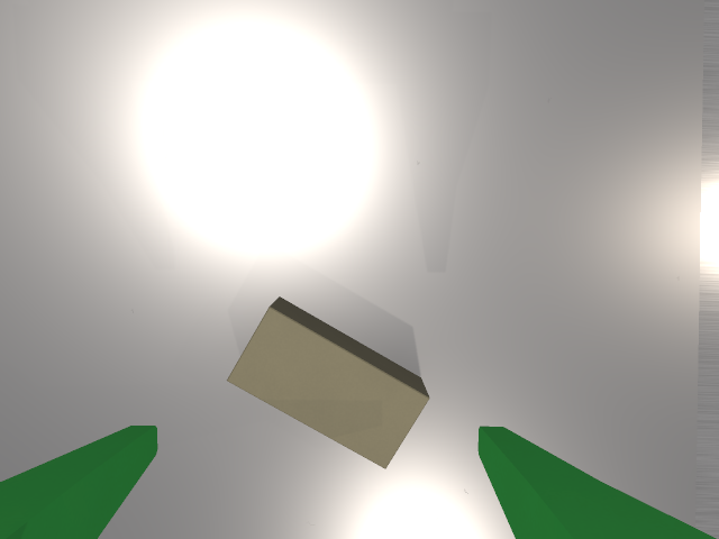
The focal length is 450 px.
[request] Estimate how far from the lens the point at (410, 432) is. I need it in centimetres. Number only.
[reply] 18.5
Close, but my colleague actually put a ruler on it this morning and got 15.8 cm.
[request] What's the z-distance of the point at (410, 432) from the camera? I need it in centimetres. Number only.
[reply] 15.8
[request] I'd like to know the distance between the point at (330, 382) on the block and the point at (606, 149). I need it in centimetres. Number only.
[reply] 11.7
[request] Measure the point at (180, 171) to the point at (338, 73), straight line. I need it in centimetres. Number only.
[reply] 6.1
